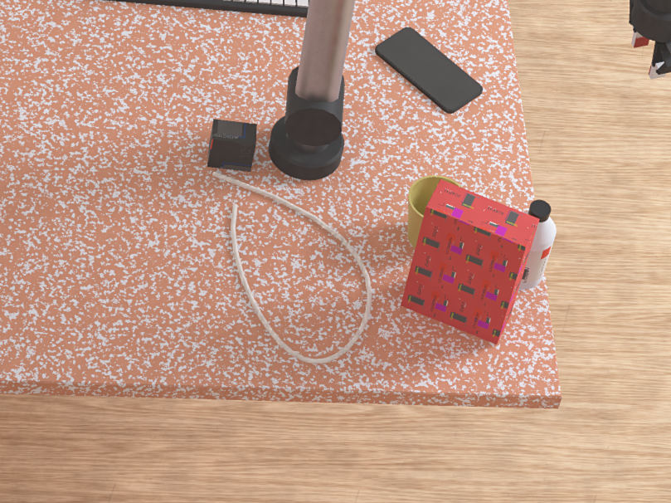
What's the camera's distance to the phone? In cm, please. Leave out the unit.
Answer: 490
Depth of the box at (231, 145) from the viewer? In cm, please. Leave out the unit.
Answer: 468
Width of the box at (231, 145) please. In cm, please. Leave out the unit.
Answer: 6
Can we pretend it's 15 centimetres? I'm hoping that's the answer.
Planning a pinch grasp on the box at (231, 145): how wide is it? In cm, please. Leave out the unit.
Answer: 6
